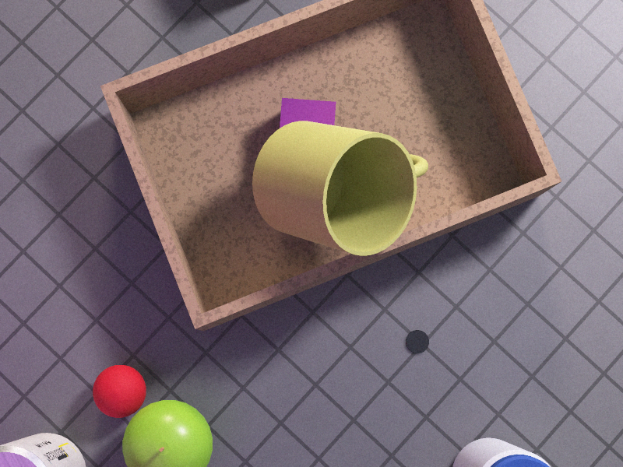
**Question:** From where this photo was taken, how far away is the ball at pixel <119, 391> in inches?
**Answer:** About 31.2 in.

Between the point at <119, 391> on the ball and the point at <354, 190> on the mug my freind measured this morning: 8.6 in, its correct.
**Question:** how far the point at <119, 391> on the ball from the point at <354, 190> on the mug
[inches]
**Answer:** 8.6 in.

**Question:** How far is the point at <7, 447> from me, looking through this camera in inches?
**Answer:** About 25.4 in.

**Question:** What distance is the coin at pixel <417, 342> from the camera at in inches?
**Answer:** About 30.1 in.

